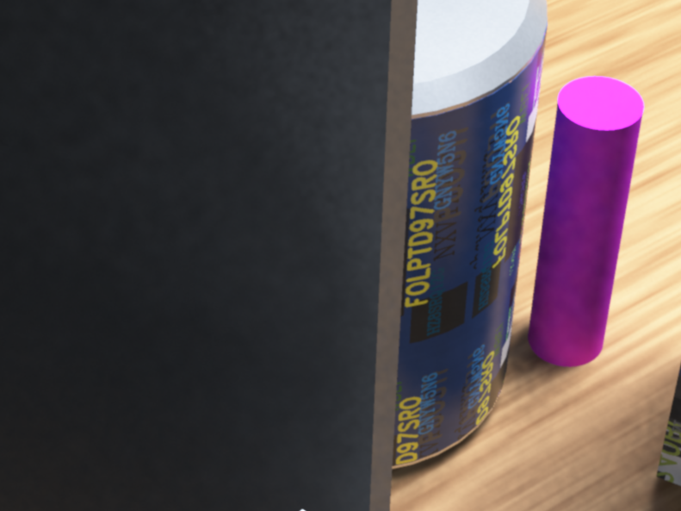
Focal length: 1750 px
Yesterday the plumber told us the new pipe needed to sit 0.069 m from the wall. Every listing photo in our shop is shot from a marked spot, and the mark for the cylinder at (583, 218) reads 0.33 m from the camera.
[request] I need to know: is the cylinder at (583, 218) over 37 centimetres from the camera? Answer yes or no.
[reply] no
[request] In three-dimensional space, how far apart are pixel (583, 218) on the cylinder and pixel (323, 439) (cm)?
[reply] about 17 centimetres
